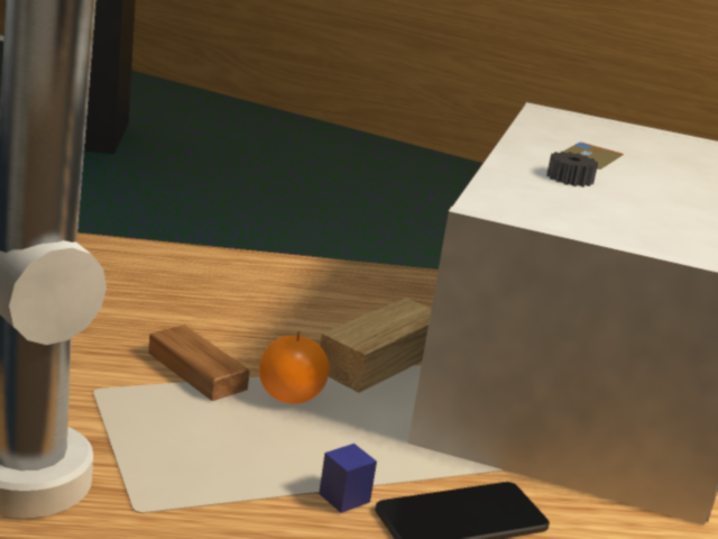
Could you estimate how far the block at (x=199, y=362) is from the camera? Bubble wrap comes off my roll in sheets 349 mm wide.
1159 mm
